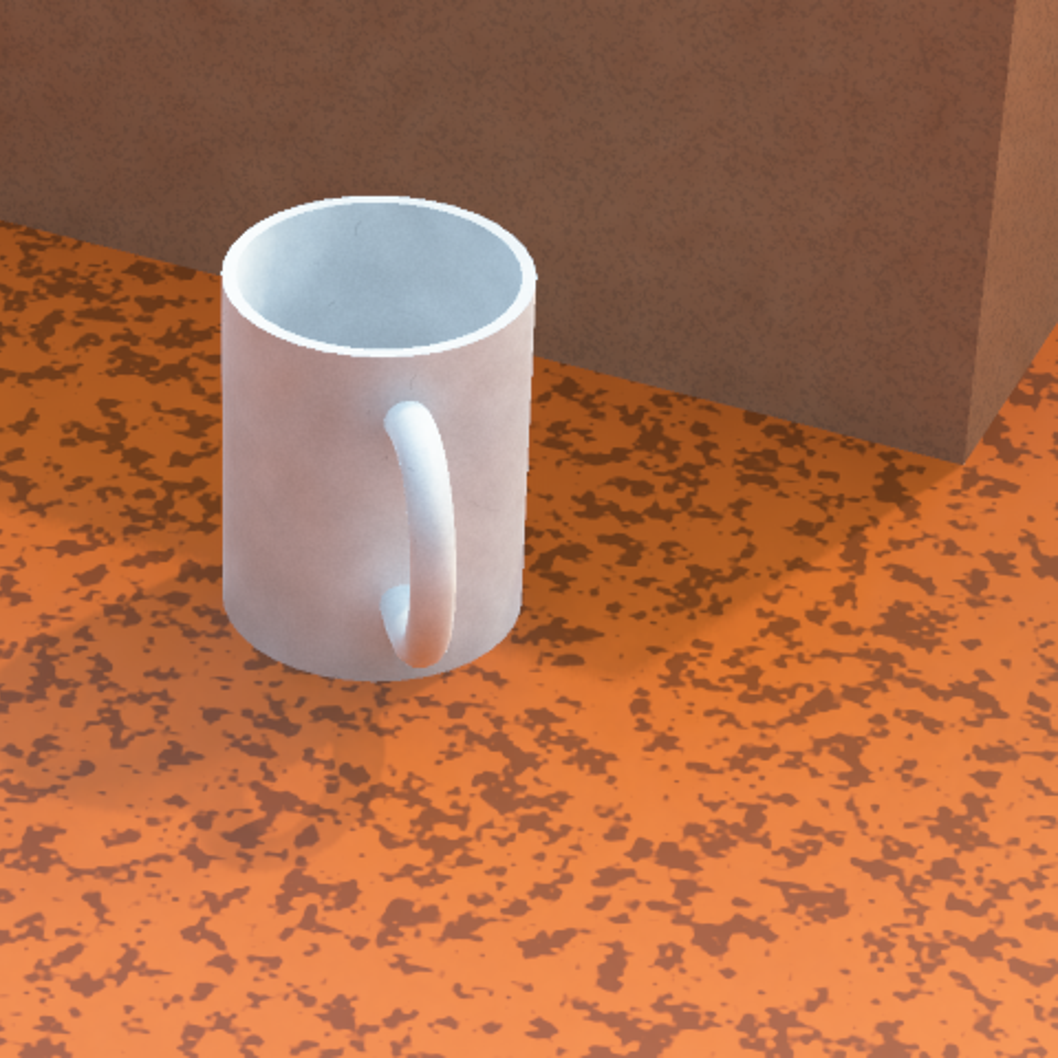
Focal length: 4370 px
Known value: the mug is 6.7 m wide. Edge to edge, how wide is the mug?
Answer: That 6.7 m doesn't fit this picture. I'd estimate 6.7 cm.
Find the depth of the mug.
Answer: about 94.7 cm
